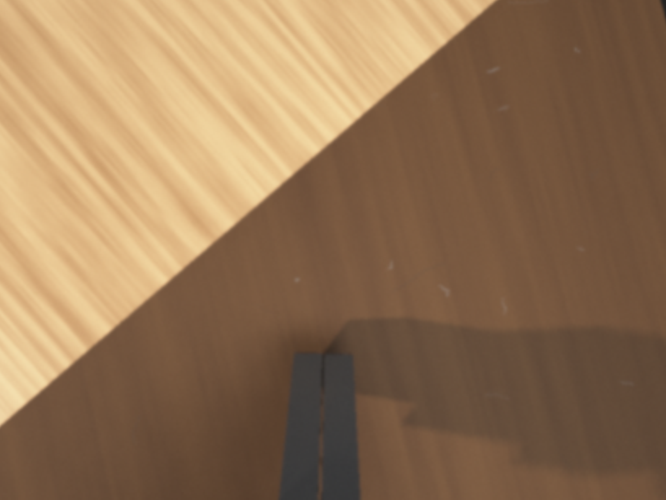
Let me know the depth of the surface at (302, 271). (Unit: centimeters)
11.7 cm
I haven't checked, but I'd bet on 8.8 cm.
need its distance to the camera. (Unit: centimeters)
11.7 cm
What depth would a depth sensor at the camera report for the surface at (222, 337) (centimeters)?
11.3 cm
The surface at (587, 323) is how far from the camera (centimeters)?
12.7 cm
